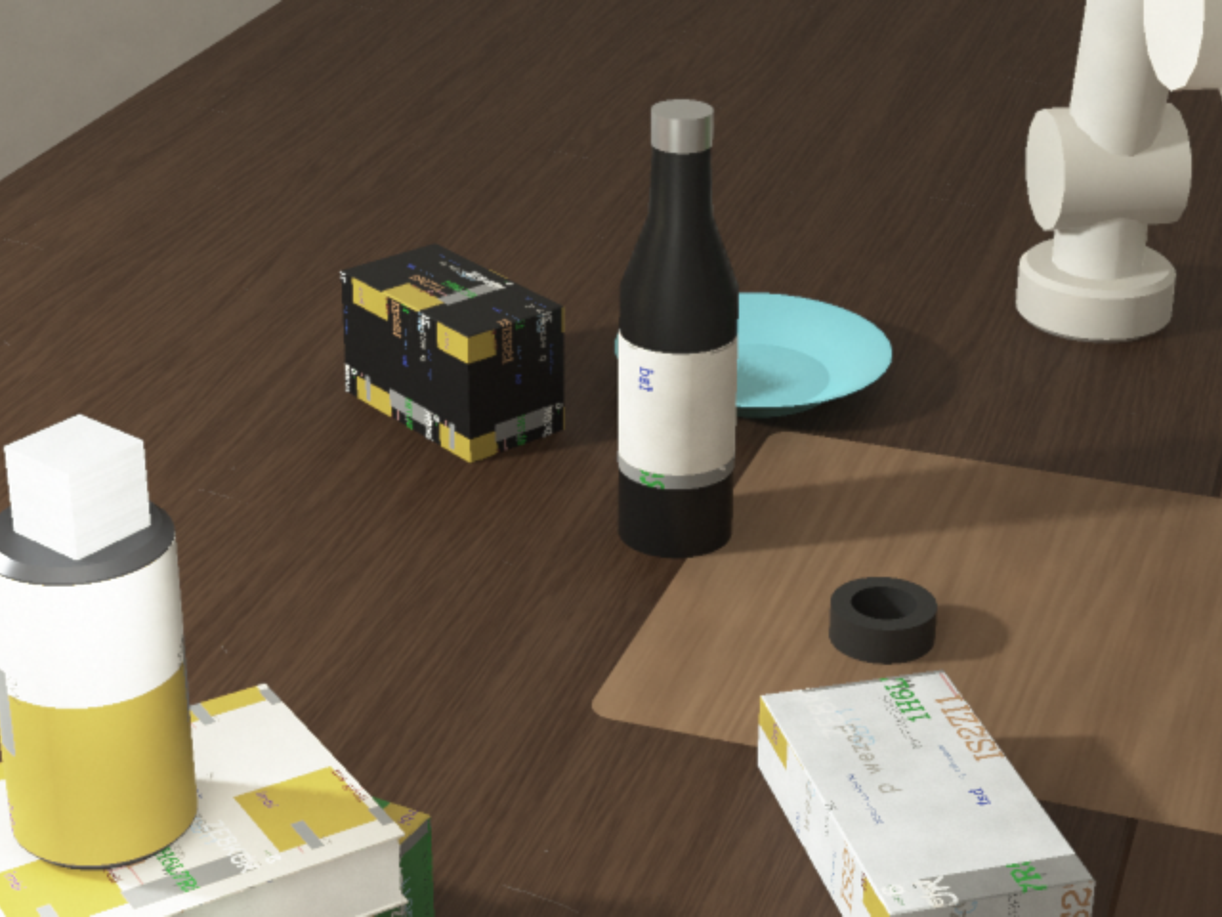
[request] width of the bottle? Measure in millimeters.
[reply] about 59 millimeters
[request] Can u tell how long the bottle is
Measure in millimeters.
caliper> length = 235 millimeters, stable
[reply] 235 millimeters
